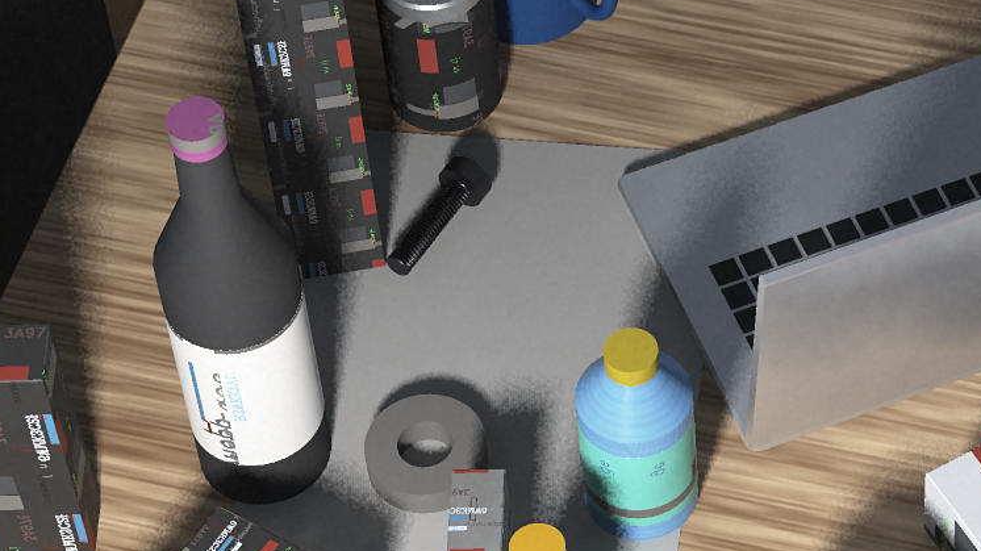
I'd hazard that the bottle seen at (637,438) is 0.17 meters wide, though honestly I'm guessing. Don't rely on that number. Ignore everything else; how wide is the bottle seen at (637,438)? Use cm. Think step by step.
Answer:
Distance ~ 203.6 cm
Endpoints: (579, 438), (694, 429)
Size in pixels = sqrt((694 - 579)**2 + (438 - 429)**2) = 115 px
Focal length ~ 3690 px
True size = distance * size in pixels / focal length = 203.6 * 115 / 3690 = 6.3 cm
